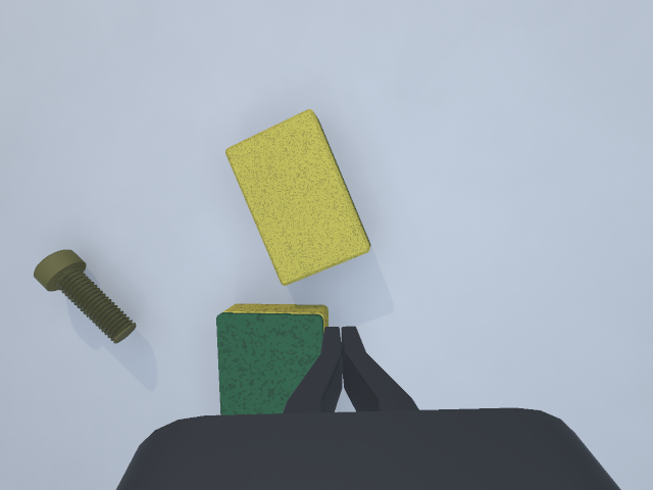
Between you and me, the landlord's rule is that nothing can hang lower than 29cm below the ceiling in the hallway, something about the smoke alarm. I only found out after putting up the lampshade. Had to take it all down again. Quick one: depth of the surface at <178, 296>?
roughly 29.5cm

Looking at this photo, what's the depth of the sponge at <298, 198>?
roughly 25.1cm

